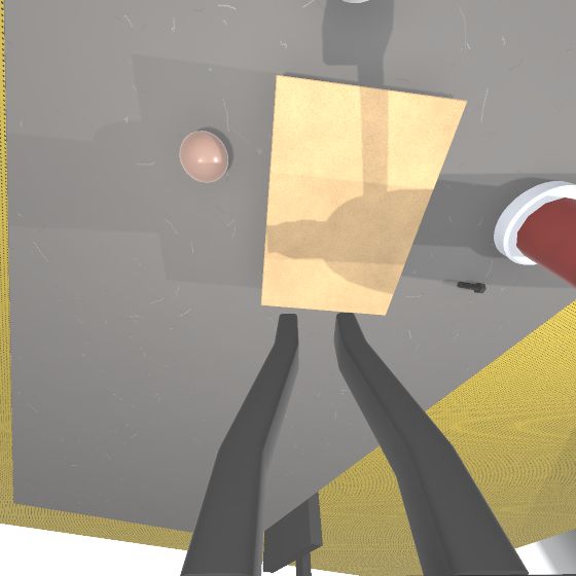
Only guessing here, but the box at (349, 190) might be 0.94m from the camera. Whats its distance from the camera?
Maybe 0.243m.
